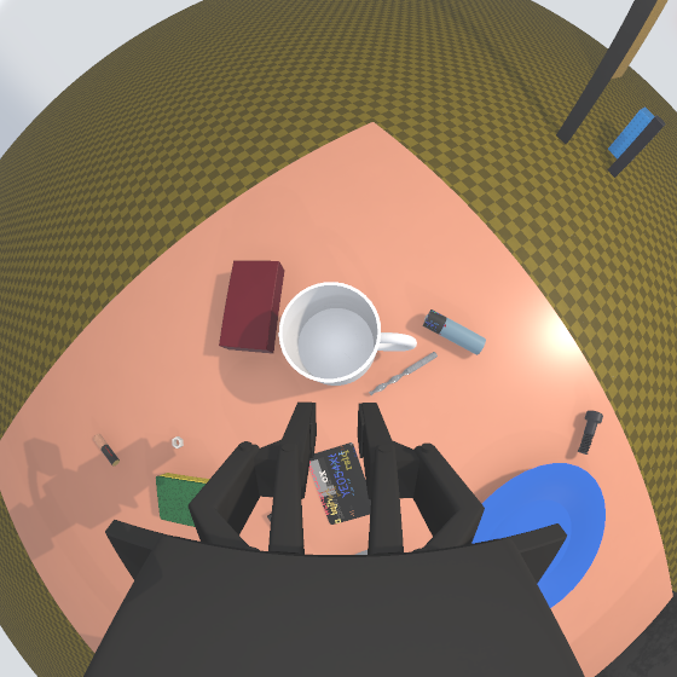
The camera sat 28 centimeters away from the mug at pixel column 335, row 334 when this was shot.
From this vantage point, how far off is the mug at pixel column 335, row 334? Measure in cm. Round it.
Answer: 28
